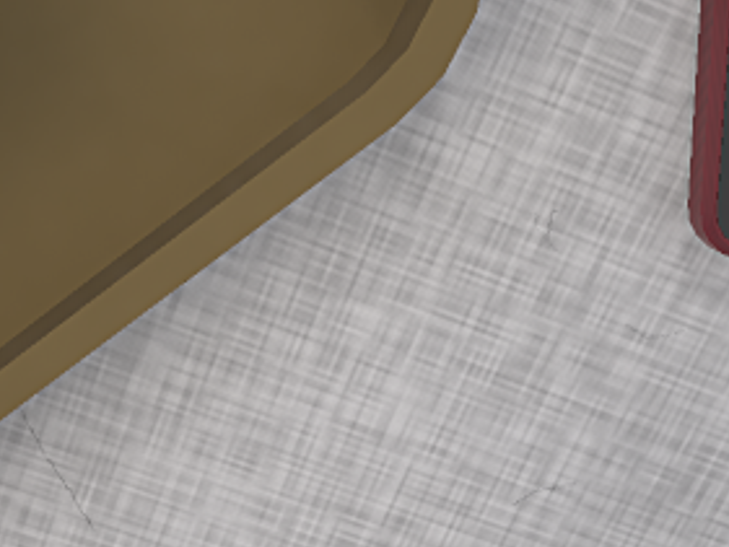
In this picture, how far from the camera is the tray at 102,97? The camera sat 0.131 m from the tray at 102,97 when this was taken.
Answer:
0.131 m.
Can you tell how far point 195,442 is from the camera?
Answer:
0.147 m.
